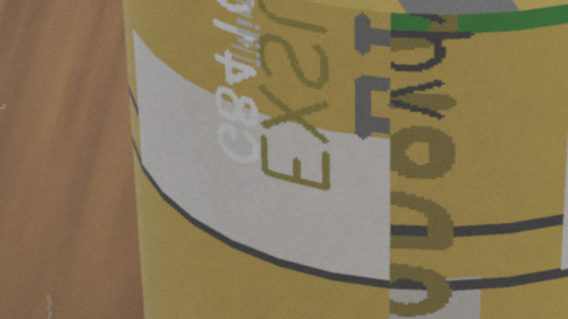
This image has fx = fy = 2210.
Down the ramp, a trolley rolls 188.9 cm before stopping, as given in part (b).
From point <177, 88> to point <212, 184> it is 1.2 cm.
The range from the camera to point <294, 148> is 24.2 cm.
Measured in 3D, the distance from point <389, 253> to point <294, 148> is 1.6 cm.
